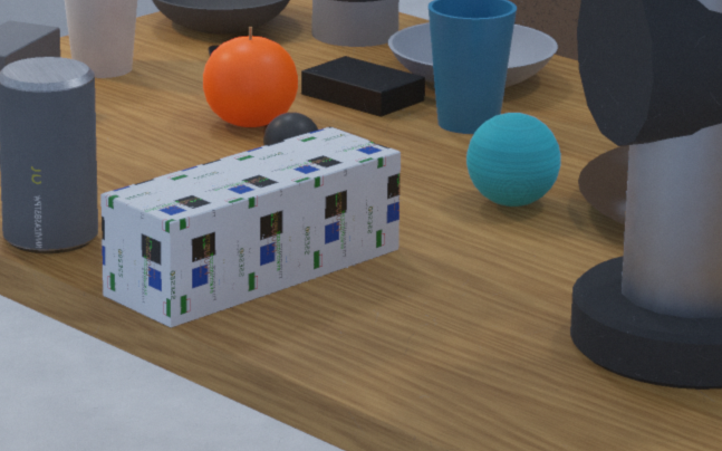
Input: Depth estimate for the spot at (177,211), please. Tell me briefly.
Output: Maybe 1.53 metres.
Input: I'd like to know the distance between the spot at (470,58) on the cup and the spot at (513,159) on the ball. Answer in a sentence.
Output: I get 0.18 metres.
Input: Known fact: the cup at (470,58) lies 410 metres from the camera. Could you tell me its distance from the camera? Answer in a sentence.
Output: I think there's been a mix-up: it looks like 1.87 metres, not 410 metres.
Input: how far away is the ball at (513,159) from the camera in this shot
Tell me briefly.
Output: Looks like 1.71 metres.
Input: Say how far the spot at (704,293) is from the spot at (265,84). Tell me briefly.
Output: Estimated: 0.5 metres.
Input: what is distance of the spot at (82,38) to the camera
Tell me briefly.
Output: Depth: 2.01 metres.
